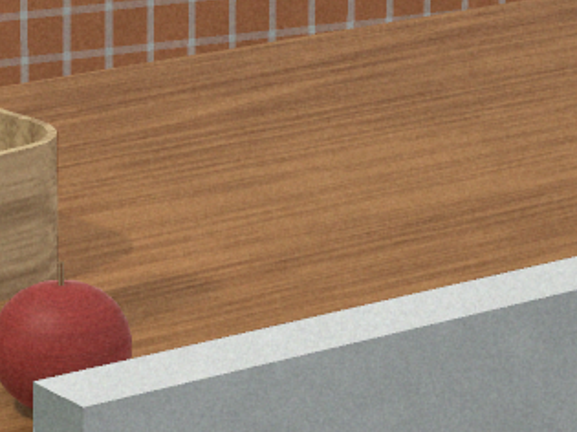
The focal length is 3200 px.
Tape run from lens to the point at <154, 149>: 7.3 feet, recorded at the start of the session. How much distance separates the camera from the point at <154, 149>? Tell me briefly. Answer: 7.3 feet from the camera.
